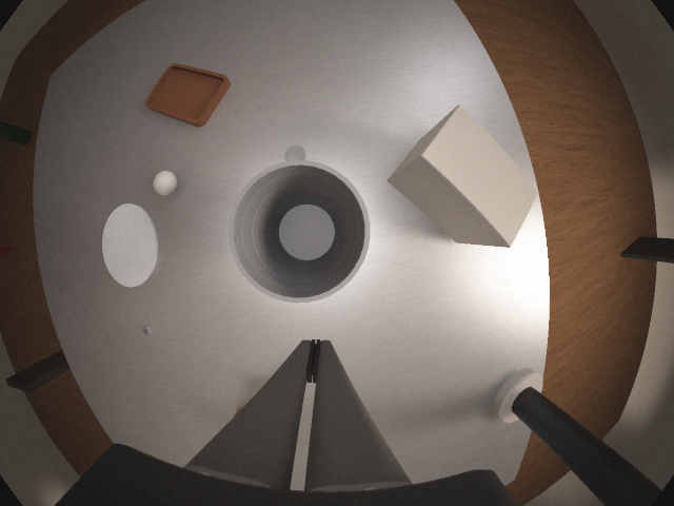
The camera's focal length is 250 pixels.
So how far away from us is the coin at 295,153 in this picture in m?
0.222 m
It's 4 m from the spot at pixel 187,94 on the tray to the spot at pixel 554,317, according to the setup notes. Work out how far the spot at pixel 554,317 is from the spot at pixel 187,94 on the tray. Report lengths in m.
4 m
